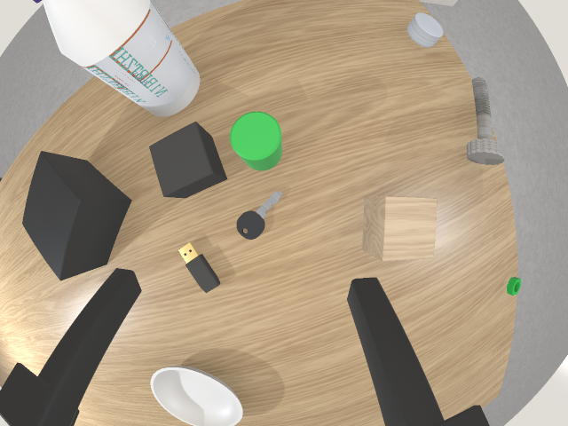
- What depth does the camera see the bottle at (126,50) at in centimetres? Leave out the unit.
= 7.6
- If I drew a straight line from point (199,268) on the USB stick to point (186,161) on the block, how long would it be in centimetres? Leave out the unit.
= 7.7
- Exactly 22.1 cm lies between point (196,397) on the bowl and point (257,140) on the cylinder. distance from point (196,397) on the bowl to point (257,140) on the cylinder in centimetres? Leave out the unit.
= 22.1
